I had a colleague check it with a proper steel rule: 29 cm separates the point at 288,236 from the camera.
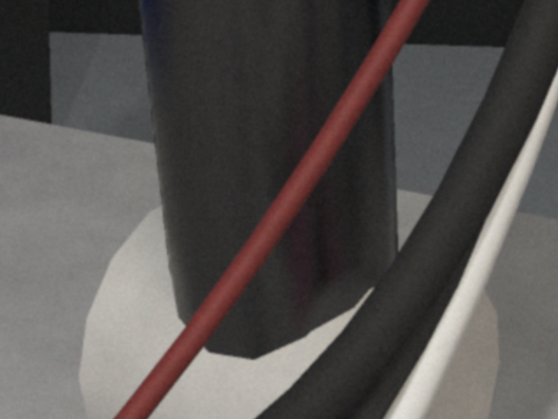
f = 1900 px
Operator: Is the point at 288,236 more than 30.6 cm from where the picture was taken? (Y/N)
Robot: N
